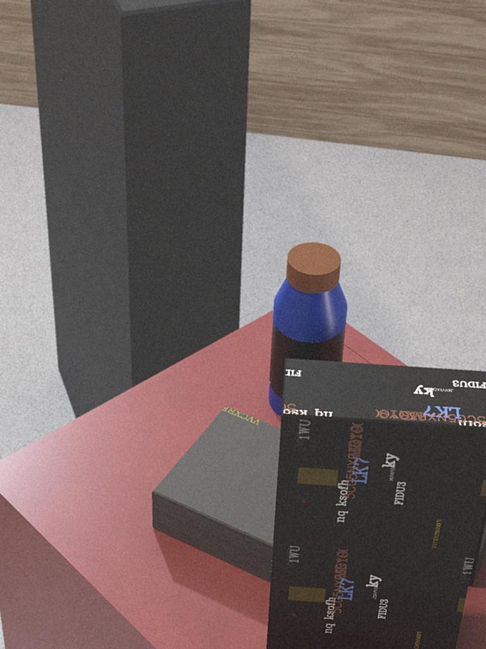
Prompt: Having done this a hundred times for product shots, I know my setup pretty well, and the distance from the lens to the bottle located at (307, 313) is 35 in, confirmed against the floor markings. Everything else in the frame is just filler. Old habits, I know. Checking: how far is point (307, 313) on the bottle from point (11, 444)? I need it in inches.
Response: It comes to 82 in.

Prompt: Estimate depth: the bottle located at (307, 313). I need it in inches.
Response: No need to estimate: it's 35 in.

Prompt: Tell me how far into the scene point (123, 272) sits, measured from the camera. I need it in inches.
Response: That's 85 in.

